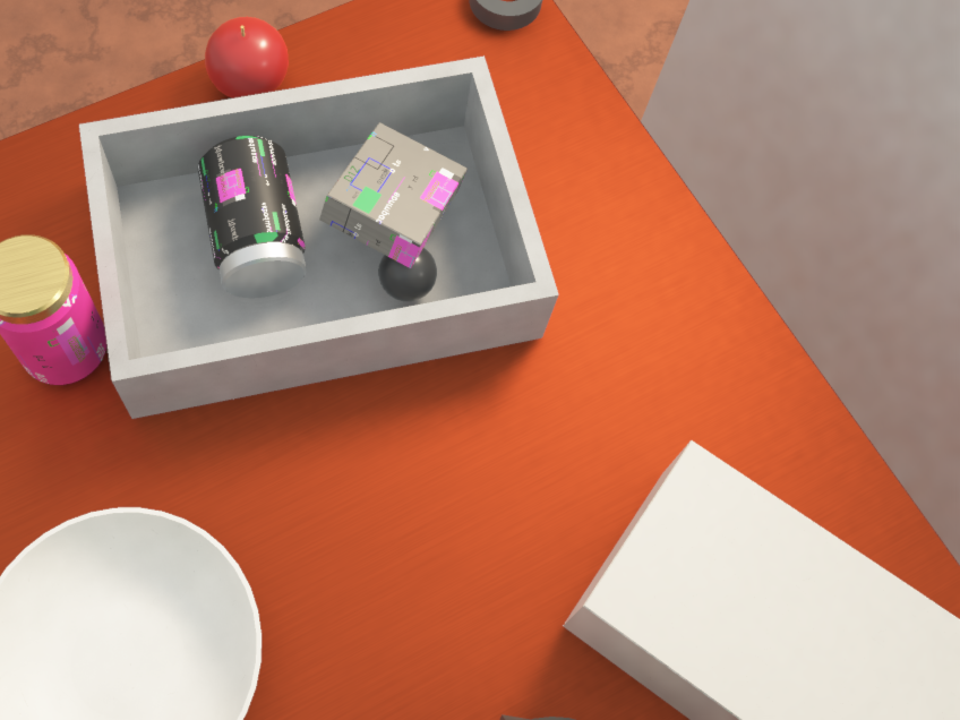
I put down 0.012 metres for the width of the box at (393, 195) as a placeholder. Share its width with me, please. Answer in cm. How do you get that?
Depth ≈ 81.3 cm
Edges: (346, 168), (441, 219)
Size in the image = √((441 − 346)² + (219 − 168)²) = 108 px
Focal length ≈ 1160 px
Physical size = depth × size in the image ÷ focal length = 81.3 × 108 ÷ 1160 = 7.6 cm
